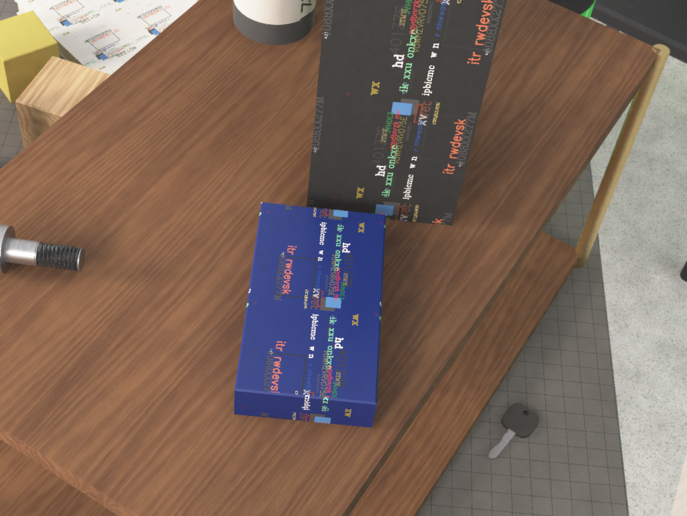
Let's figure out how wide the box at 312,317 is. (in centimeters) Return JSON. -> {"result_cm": 6.1}
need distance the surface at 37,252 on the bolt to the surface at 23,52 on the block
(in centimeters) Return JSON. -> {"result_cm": 38.7}
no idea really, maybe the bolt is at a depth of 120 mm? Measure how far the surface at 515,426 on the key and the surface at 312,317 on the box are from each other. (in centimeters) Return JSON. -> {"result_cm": 27.9}
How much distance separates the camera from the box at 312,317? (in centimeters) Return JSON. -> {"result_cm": 51.6}
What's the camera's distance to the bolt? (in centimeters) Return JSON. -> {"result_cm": 53.1}
